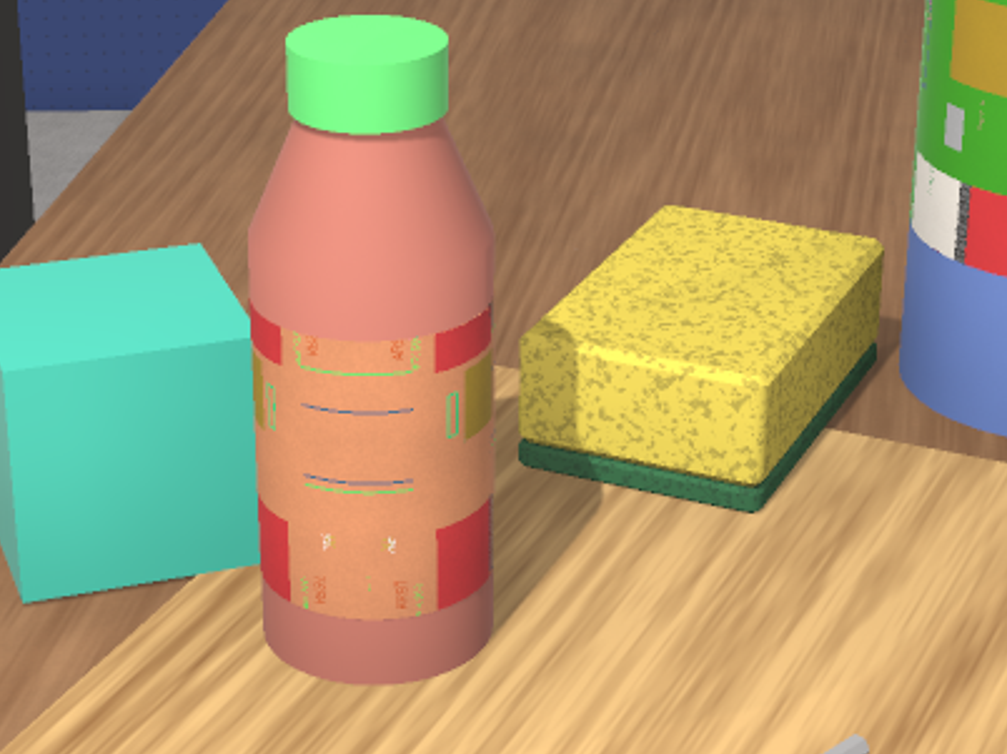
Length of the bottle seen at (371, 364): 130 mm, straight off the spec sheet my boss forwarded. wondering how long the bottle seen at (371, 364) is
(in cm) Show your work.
Real size ≈ 13.0 cm, as given
No estimate is needed, so the answer is 13.0 cm.
